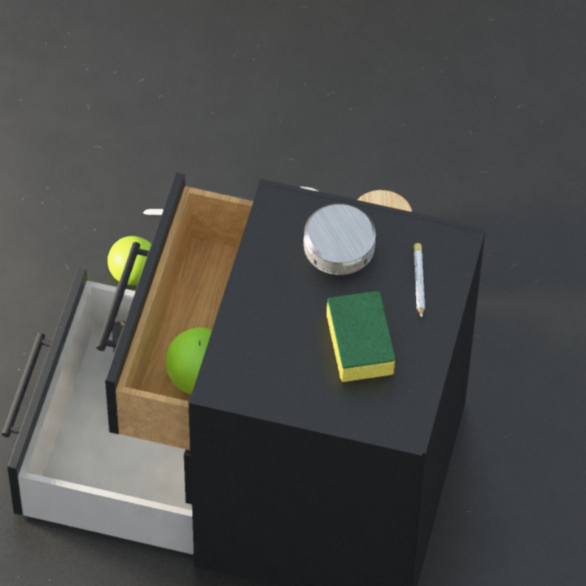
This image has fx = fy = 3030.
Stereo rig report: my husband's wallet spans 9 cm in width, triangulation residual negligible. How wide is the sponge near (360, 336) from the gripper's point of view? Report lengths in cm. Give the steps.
Distance ≈ 353.4 cm
Opposite edges: (332, 342), (387, 330)
Span in pixels = √((387 - 332)² + (342 - 330)²) = 56 px
Physical span = distance · span in pixels / focal length = 353.4 · 56 / 3030 = 6.5 cm
